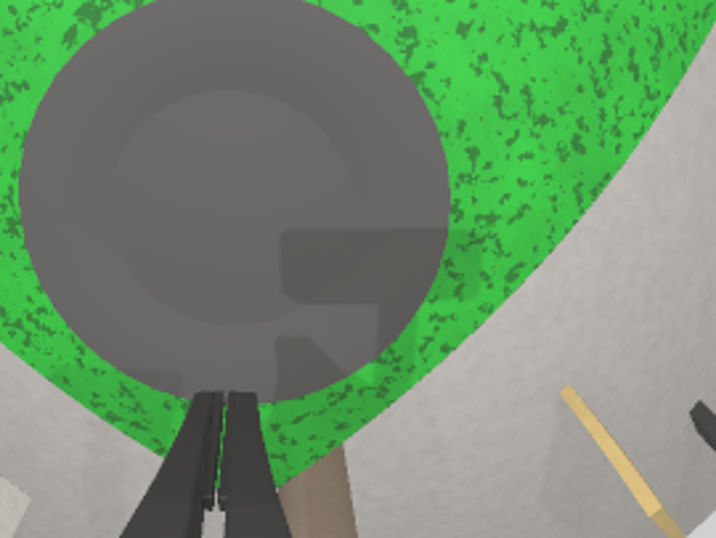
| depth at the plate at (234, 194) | 8.5 inches. |
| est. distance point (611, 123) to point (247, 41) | 8.4 inches. |
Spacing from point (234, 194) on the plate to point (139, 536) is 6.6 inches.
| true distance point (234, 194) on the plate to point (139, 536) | 6.6 inches. |
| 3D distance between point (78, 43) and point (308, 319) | 7 inches. |
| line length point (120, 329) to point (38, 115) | 4.6 inches. |
